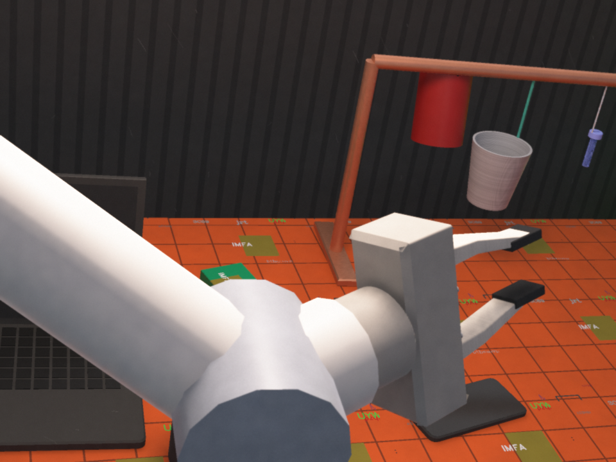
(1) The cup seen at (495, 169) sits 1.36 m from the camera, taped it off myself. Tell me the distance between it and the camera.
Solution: 1.36 m.
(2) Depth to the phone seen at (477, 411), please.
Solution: 1.179 m.
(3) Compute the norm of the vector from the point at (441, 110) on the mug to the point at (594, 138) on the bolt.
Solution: 0.24 m.
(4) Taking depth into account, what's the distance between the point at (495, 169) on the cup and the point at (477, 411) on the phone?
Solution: 0.349 m.
